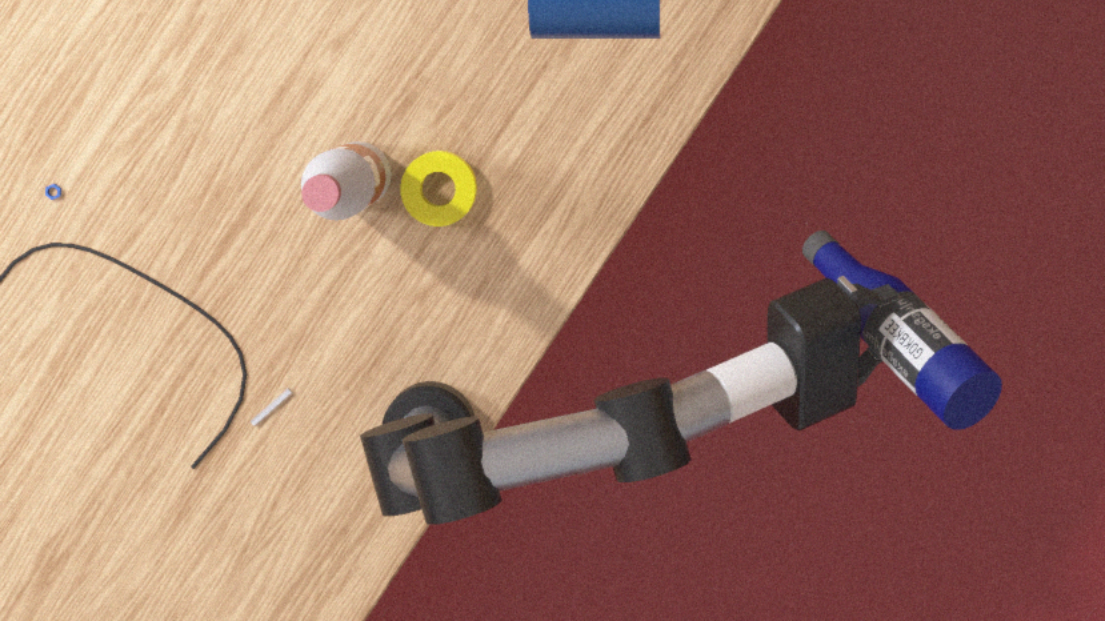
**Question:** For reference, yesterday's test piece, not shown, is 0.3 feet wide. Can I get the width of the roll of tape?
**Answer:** 0.2 feet.

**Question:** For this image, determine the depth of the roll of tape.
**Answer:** 7.2 feet.

